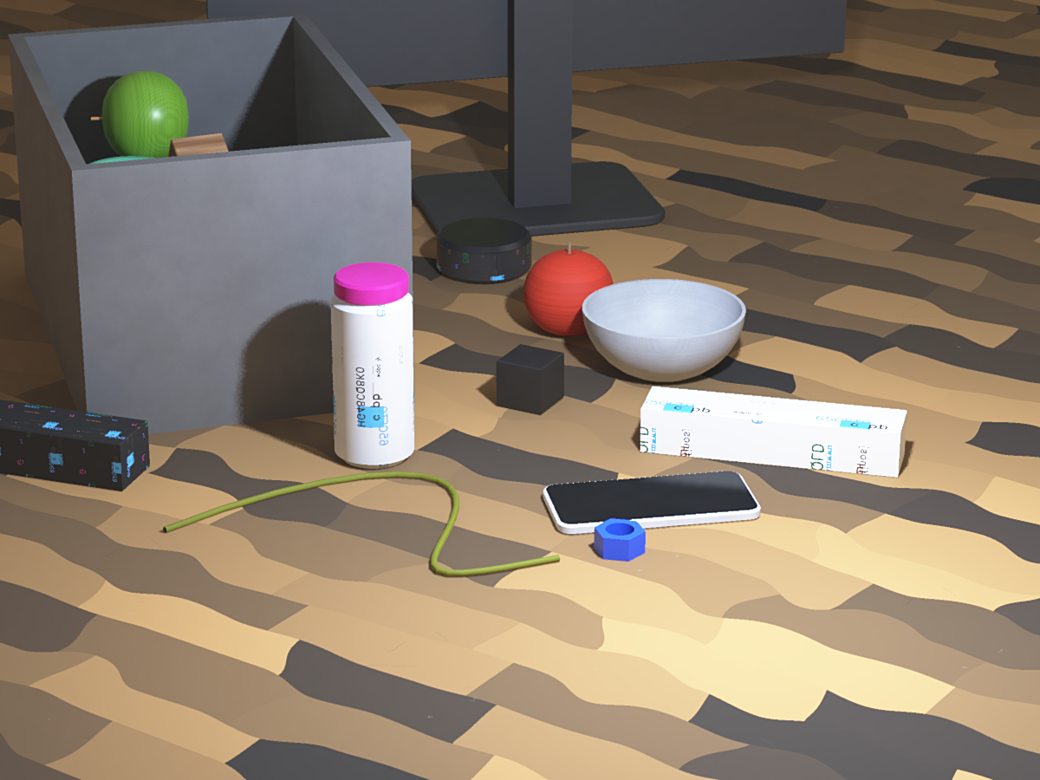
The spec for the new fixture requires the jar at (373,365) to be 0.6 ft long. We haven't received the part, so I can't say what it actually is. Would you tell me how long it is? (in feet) 0.5
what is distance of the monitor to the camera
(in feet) 8.7
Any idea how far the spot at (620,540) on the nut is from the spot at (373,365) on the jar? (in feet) 0.8
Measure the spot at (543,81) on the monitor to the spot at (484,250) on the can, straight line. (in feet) 0.7
